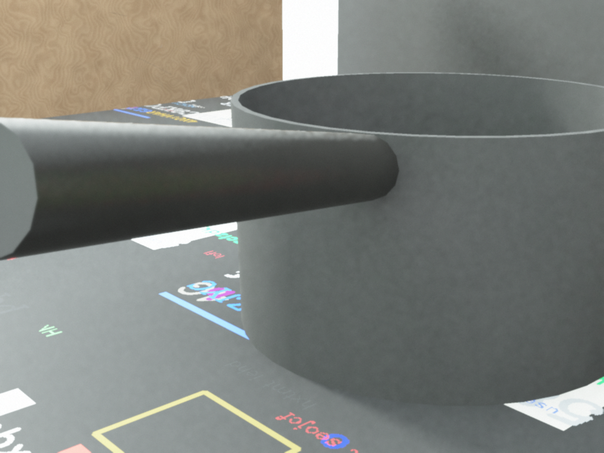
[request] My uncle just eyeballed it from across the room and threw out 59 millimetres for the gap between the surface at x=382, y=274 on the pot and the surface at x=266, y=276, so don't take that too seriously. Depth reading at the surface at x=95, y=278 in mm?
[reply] 423 millimetres.
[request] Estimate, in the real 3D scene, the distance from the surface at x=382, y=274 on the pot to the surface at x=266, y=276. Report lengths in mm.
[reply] 54 millimetres.
